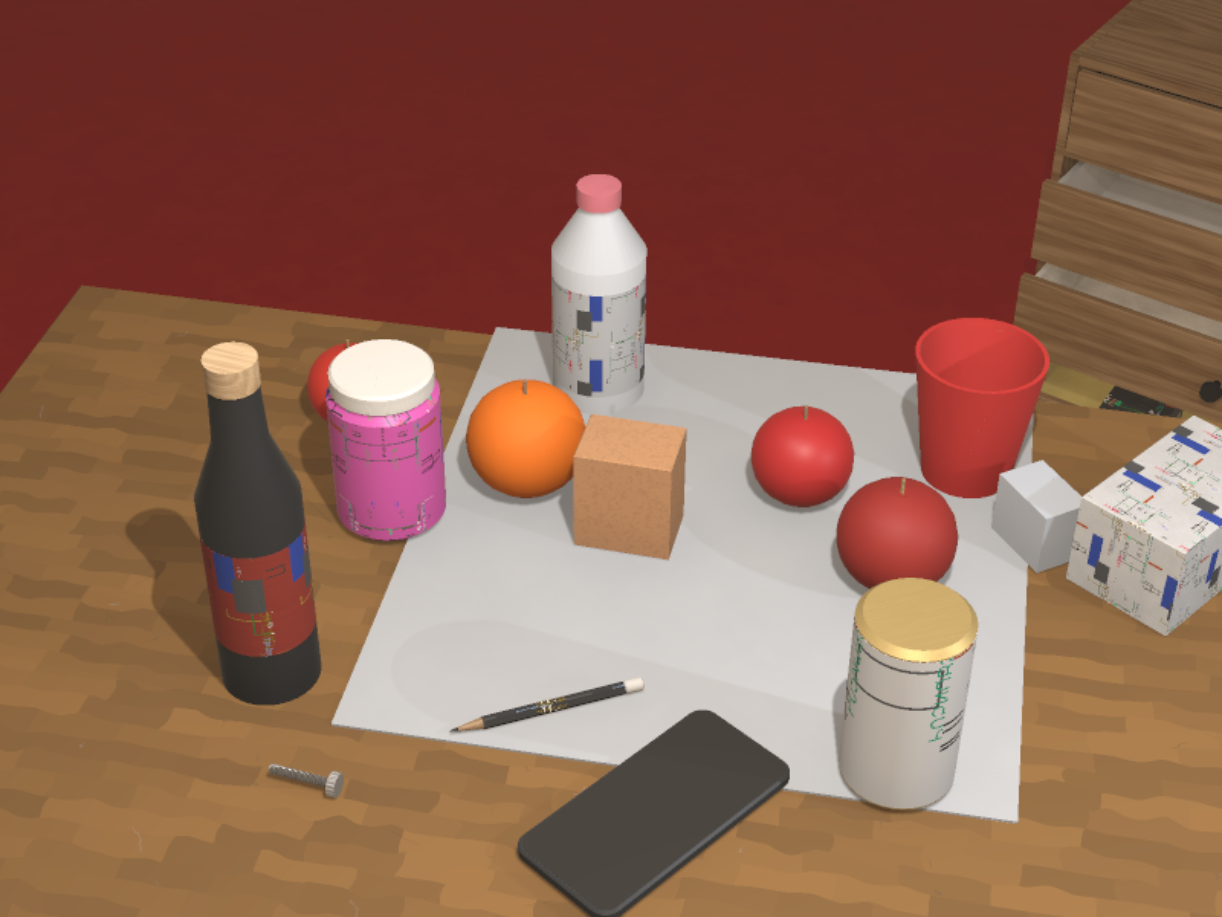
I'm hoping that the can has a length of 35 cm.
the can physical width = 6 cm
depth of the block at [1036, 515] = 127 cm
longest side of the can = 13 cm
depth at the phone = 111 cm
